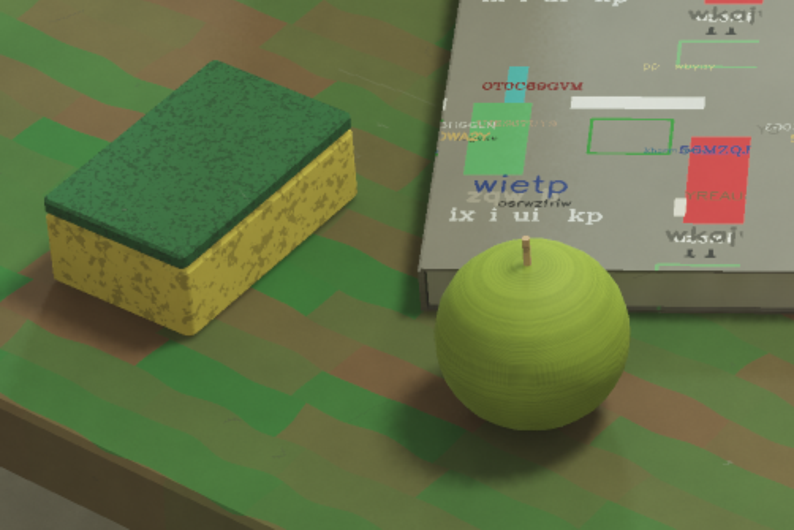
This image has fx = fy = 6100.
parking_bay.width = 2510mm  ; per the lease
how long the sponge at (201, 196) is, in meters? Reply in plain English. The true length of the sponge at (201, 196), not its pixel size, is 0.1 metres.
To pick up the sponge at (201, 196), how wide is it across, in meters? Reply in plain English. Edge to edge, the sponge at (201, 196) spans 0.07 metres.
